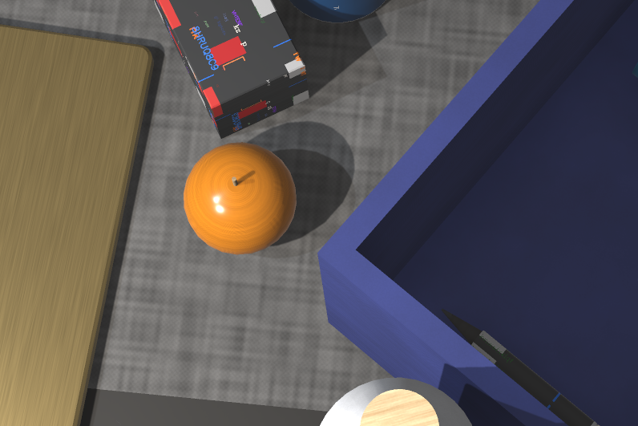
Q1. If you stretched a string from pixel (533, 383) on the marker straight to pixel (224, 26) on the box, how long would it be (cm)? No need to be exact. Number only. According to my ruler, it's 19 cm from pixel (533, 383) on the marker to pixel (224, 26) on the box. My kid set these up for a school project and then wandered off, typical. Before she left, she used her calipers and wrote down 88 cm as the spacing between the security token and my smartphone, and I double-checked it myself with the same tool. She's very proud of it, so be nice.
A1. 19

